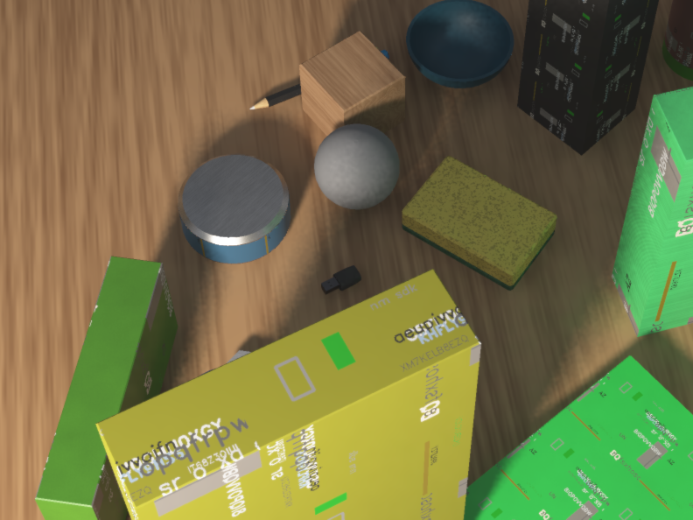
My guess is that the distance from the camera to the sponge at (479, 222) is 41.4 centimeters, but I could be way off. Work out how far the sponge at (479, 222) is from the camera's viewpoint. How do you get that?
Physical size ≈ 10.6 cm
Opposite edges: (421, 188), (537, 255)
Size in pixels = √((537 − 421)² + (255 − 188)²) = 134 px
Focal length ≈ 1490 px
Distance = focal length × physical size / size in pixels = 1490 × 10.6 / 134 = 117.9 cm
